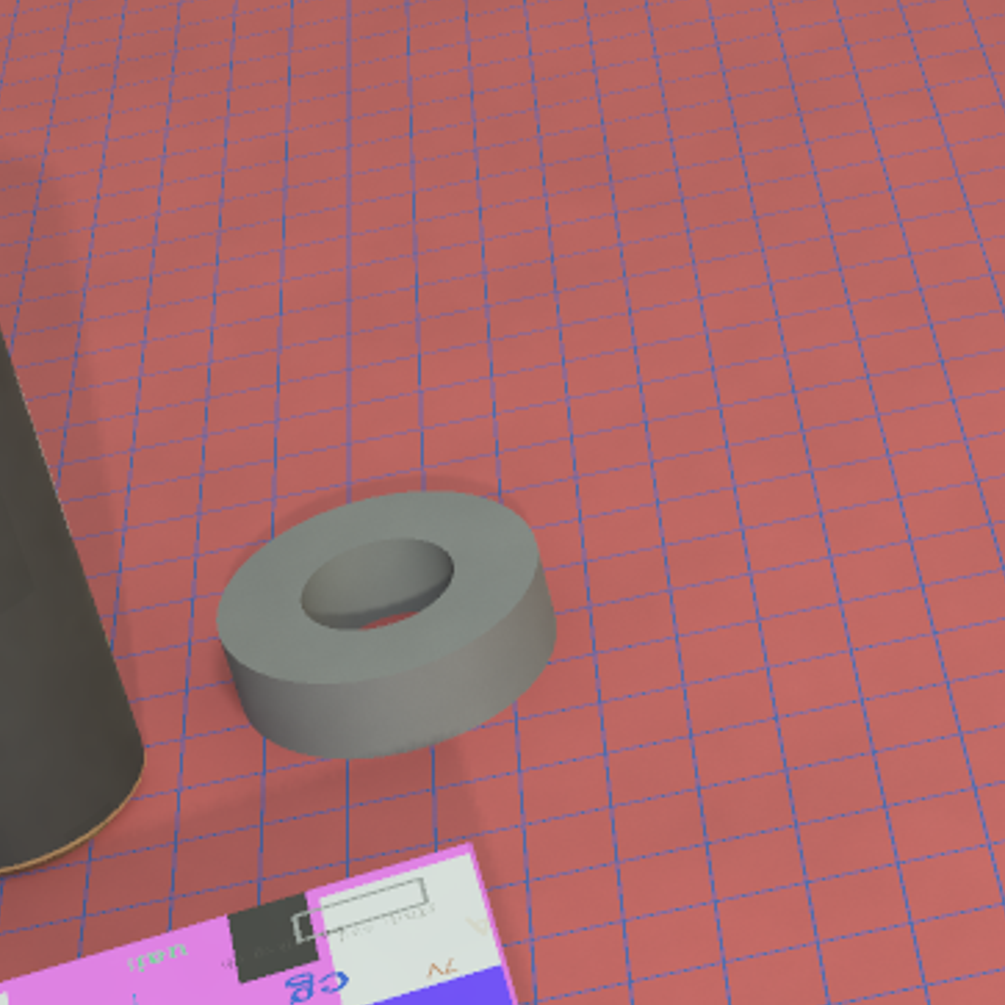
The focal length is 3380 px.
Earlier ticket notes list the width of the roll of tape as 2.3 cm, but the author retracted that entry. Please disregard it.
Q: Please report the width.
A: 6.4 cm.
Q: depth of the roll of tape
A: 66.5 cm.
